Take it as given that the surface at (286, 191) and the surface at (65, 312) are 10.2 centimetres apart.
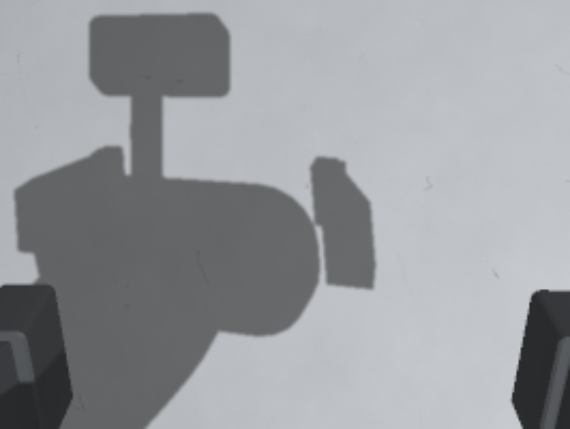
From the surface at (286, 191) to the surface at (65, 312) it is 10.2 centimetres.
